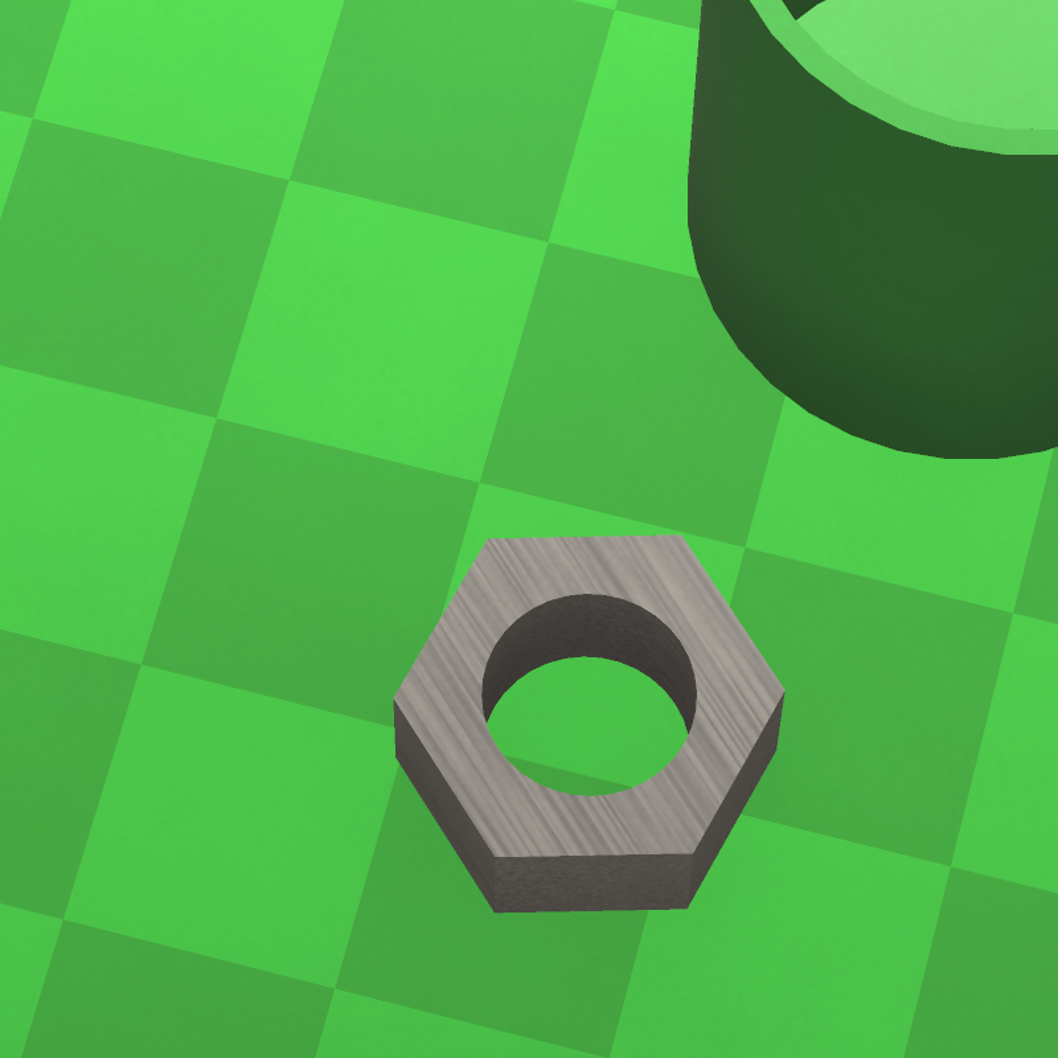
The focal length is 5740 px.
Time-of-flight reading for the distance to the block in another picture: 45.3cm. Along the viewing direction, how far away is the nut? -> approx. 66.2cm
